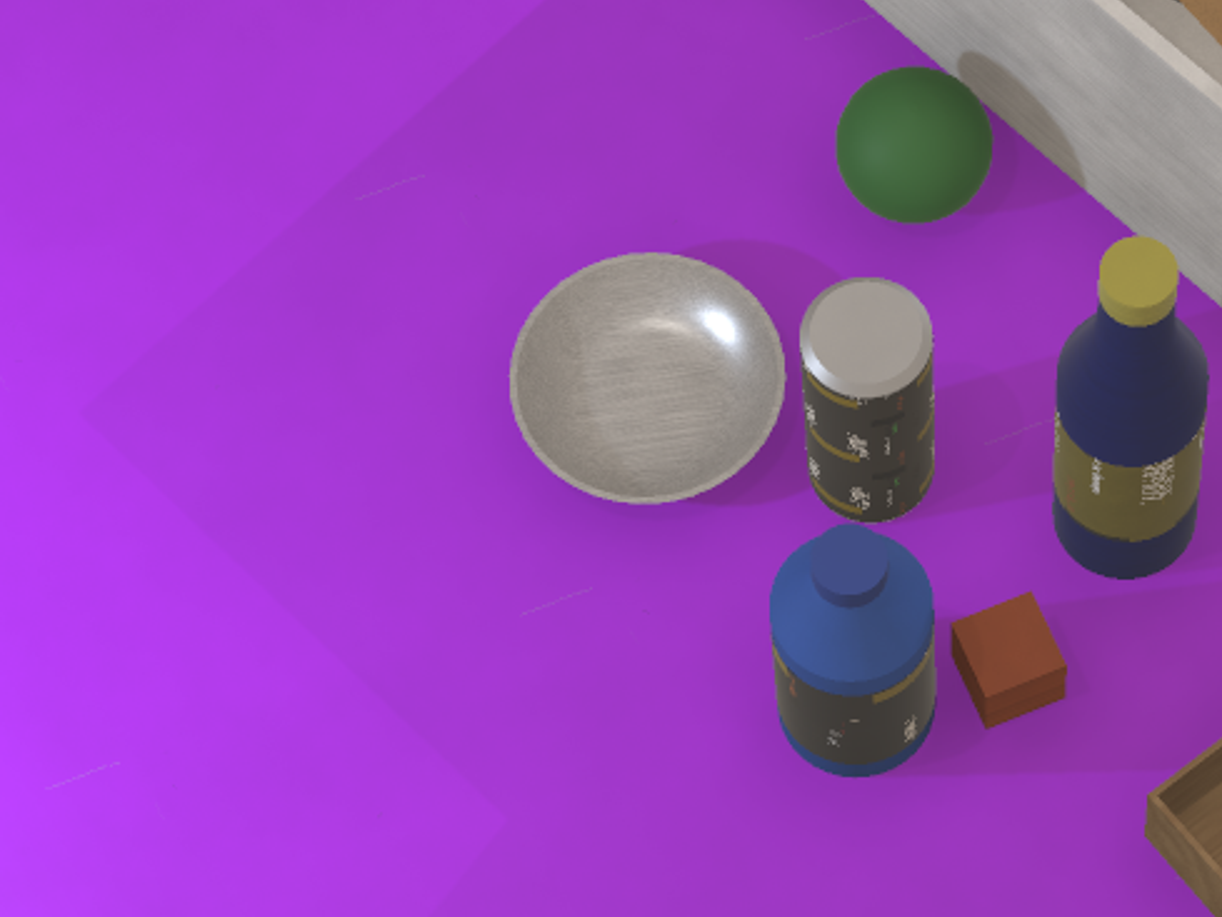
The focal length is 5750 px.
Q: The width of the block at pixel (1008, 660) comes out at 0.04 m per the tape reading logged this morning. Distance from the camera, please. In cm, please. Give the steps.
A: Actual size = 4.0 cm (given)
Edge pixels: (964, 678), (1054, 641)
Apparent size = √((1054 - 964)² + (678 - 641)²) = 97 px
Distance from the camera = focal length × actual size / apparent size = 5750 × 4.0 / 97 = 237.1 cm
